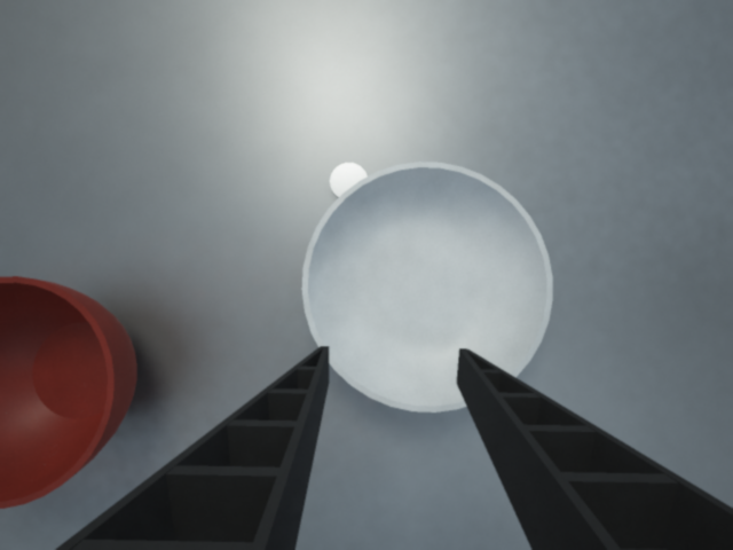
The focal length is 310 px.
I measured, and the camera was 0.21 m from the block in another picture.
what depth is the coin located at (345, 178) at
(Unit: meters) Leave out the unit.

0.19

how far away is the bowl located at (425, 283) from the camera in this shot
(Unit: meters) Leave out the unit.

0.182

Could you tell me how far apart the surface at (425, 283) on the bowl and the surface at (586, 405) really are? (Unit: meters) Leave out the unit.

0.118

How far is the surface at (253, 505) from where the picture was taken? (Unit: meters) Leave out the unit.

0.054

